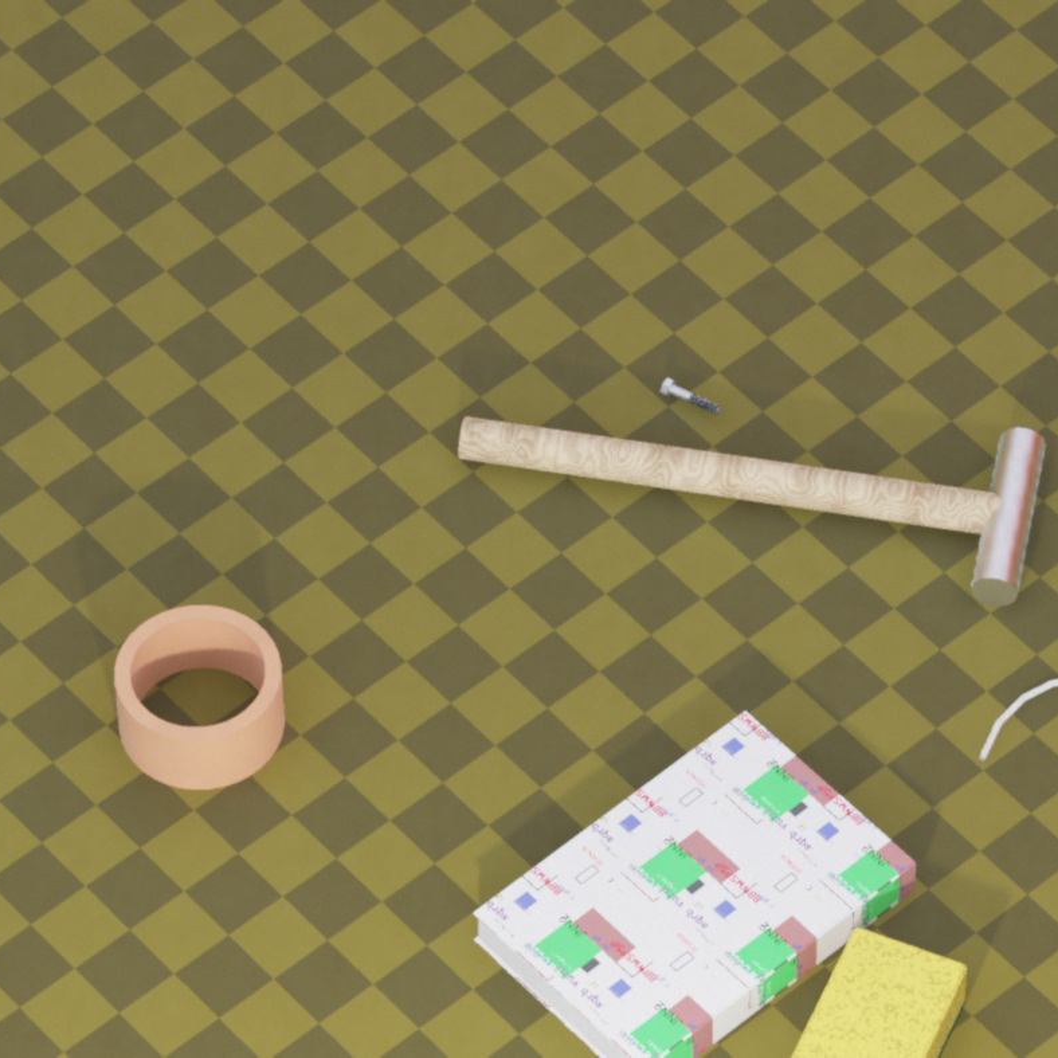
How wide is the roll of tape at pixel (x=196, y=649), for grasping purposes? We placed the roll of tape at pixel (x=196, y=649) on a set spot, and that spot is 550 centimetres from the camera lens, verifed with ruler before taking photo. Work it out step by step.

Distance from the camera ≈ 550.0 cm (given)
Opposite edges: (117, 702), (282, 691)
Apparent size = √((282 - 117)² + (702 - 691)²) = 165 px
Focal length ≈ 7570 px
Real size = distance from the camera × apparent size / focal length = 550.0 × 165 / 7570 = 12.0 cm
